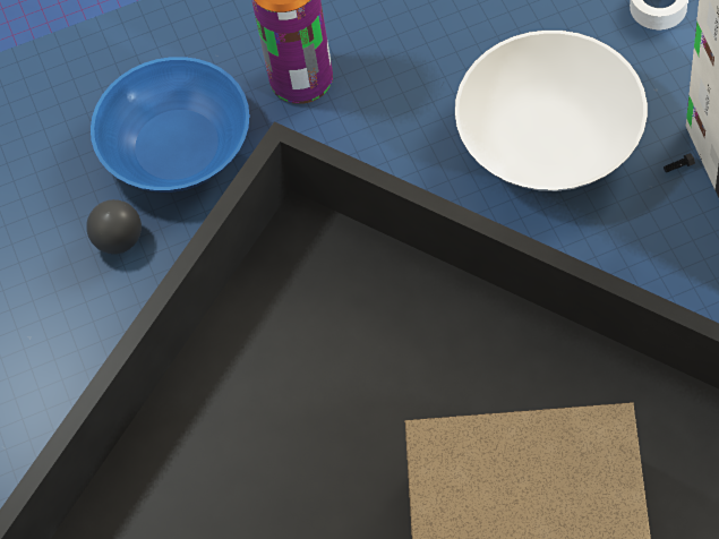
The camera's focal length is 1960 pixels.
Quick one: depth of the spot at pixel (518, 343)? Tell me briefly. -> 1.48 meters.
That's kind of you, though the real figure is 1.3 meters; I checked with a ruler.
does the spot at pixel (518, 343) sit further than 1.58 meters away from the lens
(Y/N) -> N.
